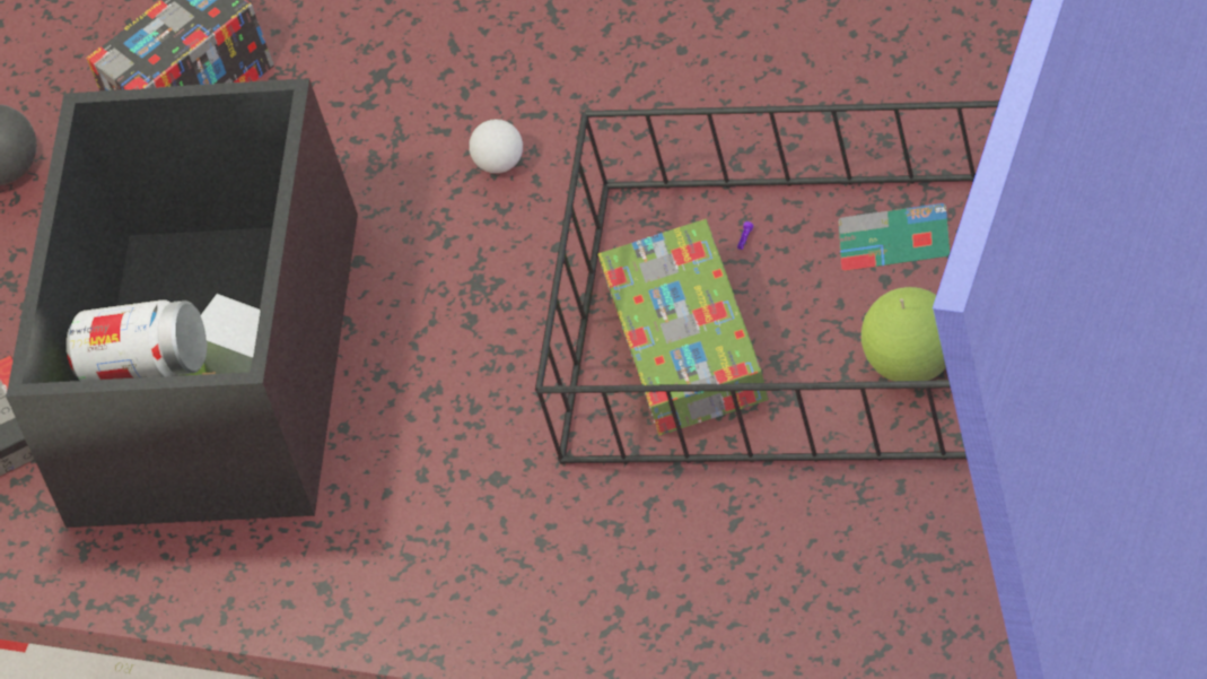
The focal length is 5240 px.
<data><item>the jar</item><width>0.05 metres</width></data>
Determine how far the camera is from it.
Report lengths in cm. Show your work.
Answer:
Physical size ~ 5.0 cm (your figure)
Opposite edges: (134, 305), (138, 378)
Size in the image = sqrt((138 - 134)**2 + (378 - 305)**2) = 73 px
Distance = focal length * physical size / size in the image = 5240 * 5.0 / 73 = 358.9 cm
